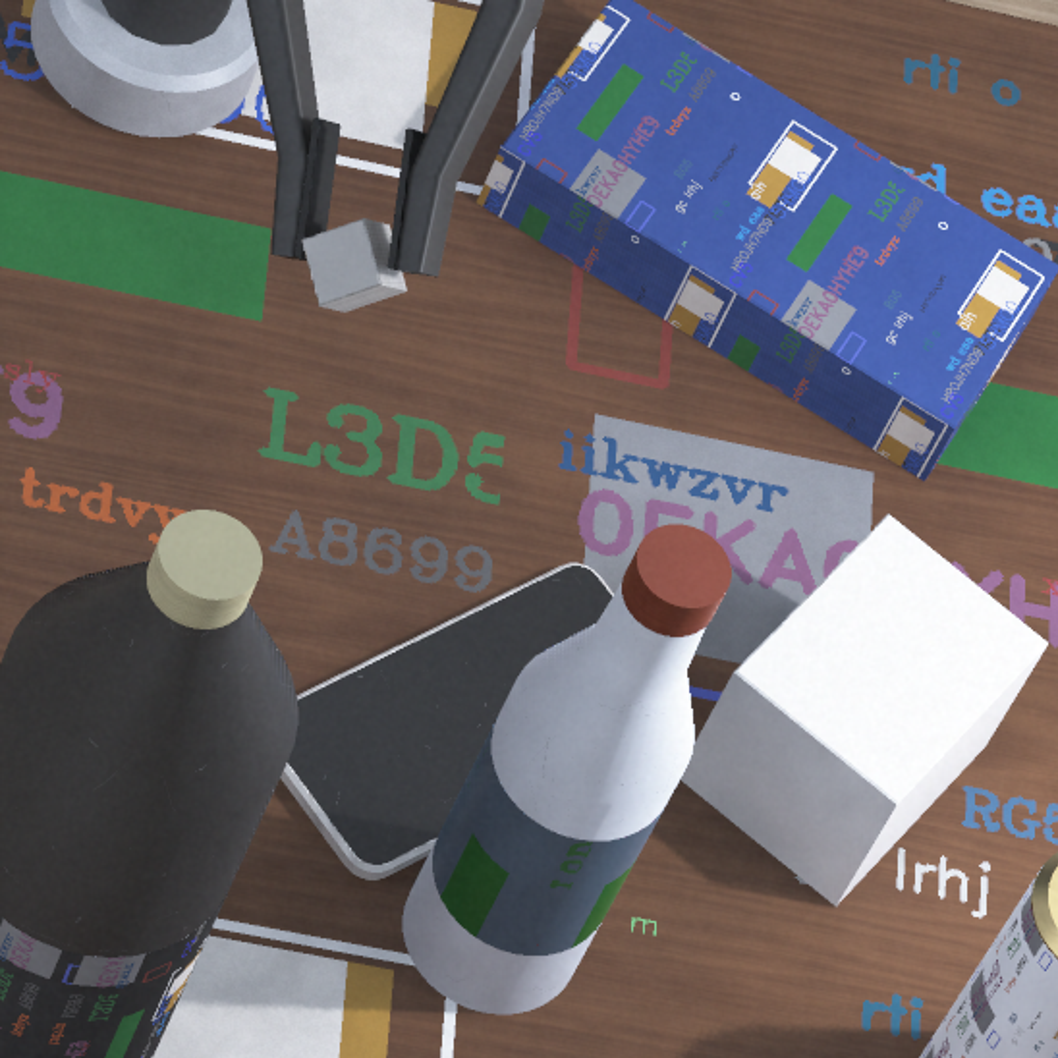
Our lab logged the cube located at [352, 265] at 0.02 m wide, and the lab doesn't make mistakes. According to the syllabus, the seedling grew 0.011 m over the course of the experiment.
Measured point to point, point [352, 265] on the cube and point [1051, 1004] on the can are 0.33 m apart.
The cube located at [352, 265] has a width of 0.02 m.
